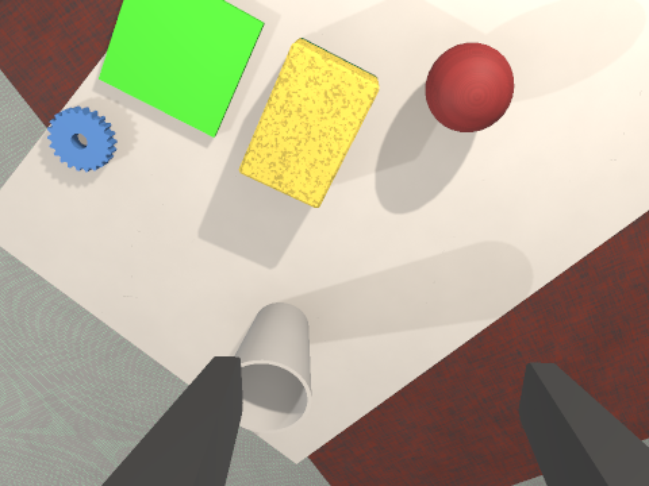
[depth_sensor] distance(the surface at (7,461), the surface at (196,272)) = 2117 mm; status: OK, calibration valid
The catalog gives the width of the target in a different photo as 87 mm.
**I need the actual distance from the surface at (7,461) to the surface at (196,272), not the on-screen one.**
2117 mm.

